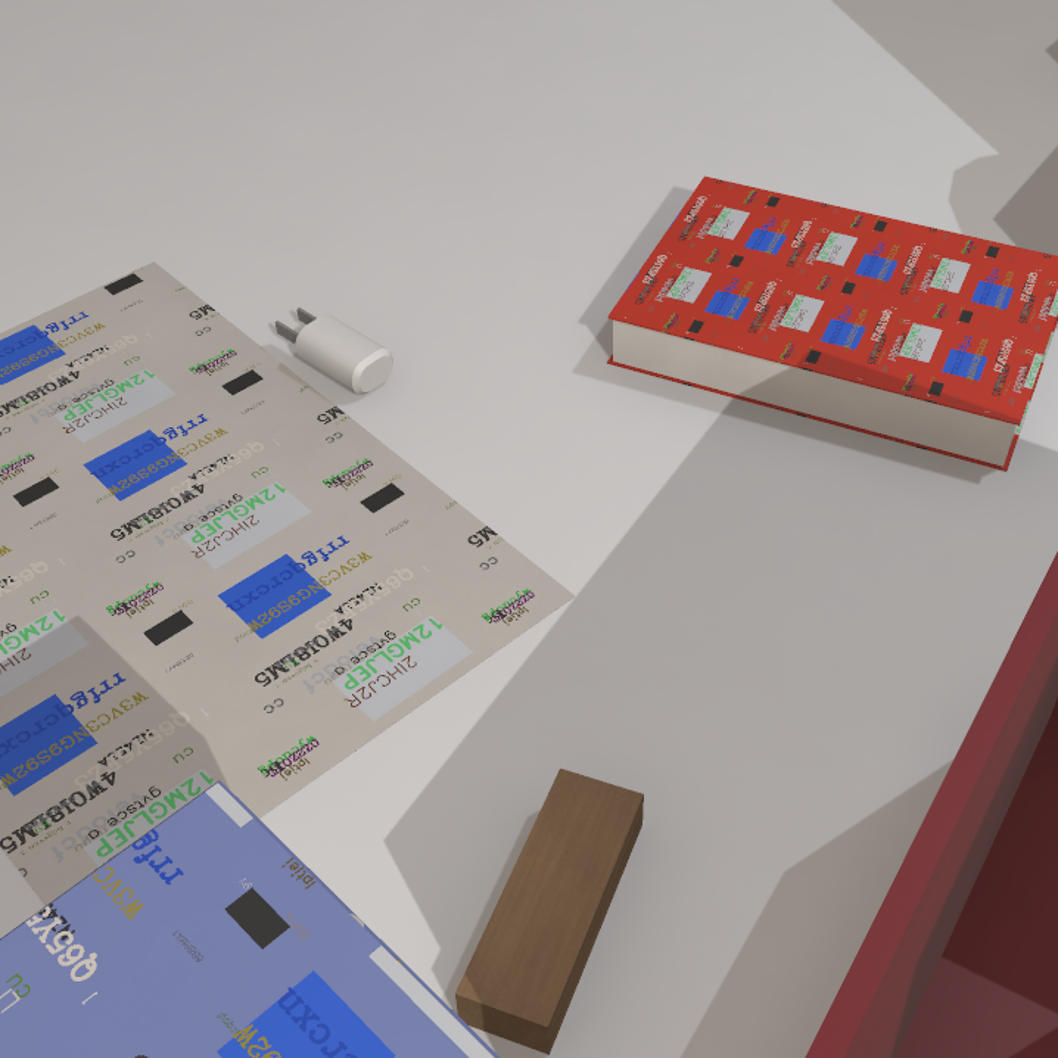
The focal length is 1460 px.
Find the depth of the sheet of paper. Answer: about 55.7 cm
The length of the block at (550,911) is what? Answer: about 8.5 cm
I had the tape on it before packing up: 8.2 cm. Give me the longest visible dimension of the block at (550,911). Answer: 8.2 cm
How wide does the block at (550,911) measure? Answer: about 3 cm
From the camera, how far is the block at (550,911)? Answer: about 42.1 cm
